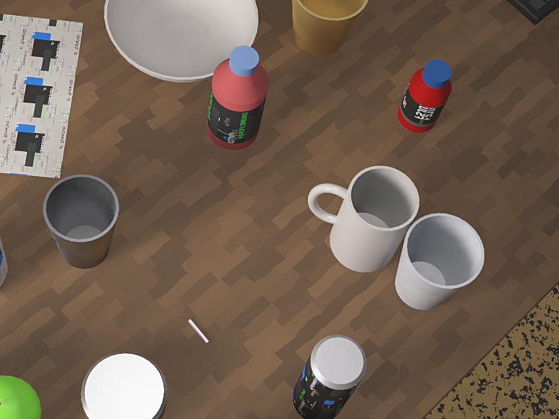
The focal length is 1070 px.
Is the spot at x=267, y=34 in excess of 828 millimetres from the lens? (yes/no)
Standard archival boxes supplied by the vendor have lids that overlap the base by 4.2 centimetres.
Yes.
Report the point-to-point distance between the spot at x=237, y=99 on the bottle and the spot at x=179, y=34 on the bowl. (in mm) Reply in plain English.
It comes to 190 millimetres.
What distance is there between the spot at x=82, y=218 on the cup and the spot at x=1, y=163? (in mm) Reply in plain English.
120 millimetres
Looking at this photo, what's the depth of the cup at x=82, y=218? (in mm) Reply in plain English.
I'd estimate 1144 millimetres.
